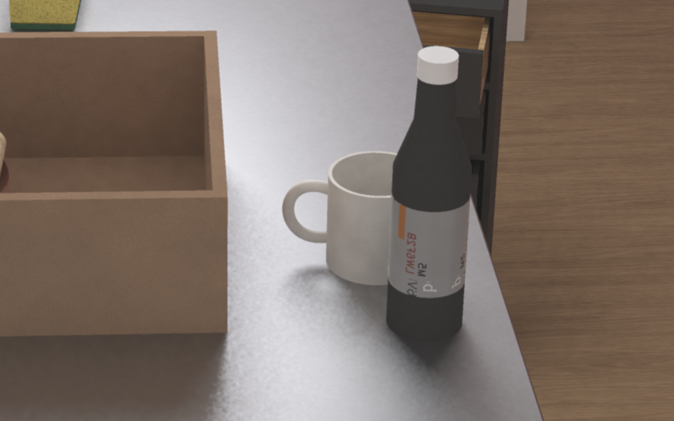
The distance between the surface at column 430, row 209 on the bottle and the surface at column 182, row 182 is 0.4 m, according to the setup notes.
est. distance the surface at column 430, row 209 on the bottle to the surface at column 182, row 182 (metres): 0.4
